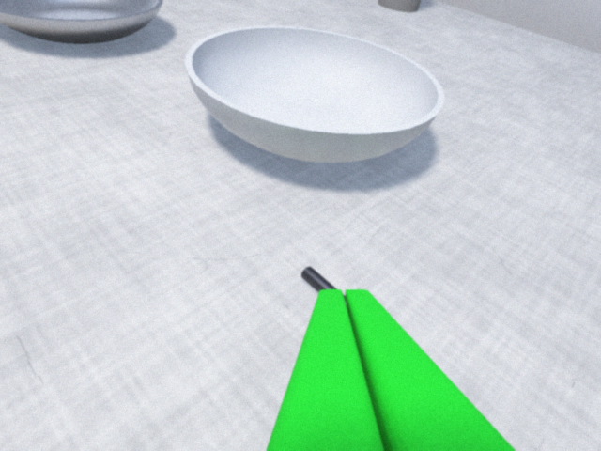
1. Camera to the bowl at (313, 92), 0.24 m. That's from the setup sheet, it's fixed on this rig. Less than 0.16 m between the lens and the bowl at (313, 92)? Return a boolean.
false
